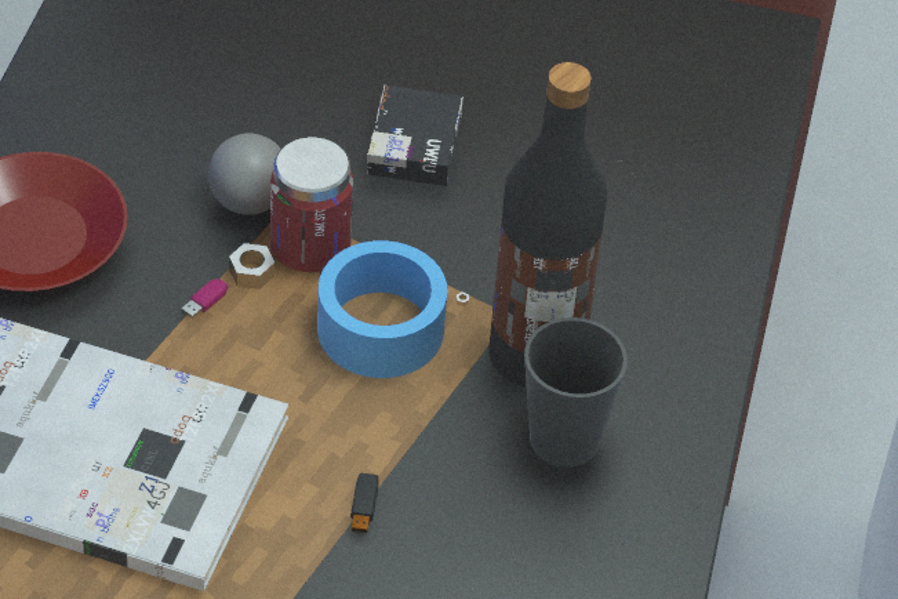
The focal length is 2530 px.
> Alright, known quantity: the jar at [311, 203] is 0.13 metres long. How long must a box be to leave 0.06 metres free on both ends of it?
0.25 metres
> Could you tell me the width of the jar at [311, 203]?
0.08 metres
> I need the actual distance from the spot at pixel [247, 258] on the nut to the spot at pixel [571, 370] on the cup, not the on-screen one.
0.35 metres
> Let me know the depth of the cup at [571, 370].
2.31 metres
